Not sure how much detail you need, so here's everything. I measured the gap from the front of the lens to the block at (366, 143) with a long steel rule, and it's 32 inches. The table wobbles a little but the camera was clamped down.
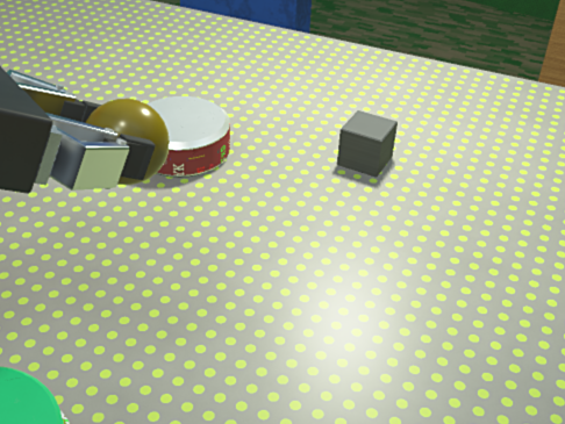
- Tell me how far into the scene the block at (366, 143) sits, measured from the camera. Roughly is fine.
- You said it's 32 inches.
